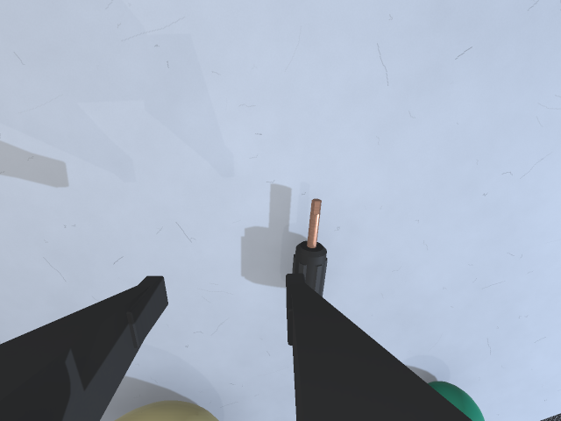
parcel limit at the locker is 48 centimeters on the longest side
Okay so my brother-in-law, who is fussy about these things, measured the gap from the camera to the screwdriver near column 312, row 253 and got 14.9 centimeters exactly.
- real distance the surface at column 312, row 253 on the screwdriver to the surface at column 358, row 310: 7.8 centimeters
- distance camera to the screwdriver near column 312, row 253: 14.9 centimeters
